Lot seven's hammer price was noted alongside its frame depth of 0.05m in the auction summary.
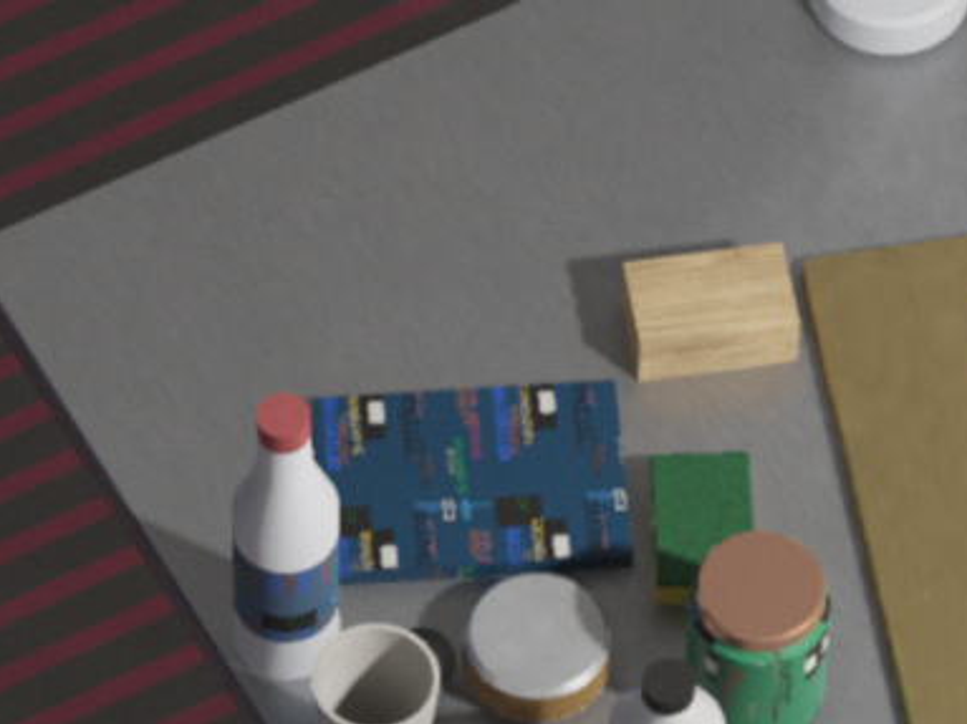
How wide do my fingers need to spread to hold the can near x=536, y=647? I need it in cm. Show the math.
Distance from the camera ≈ 515.1 cm
Edges: (463, 648), (609, 648)
Size in the image = 609 - 463 = 146 px
Focal length ≈ 9020 px
Real size = distance from the camera * size in the image / focal length = 515.1 * 146 / 9020 = 8.3 cm
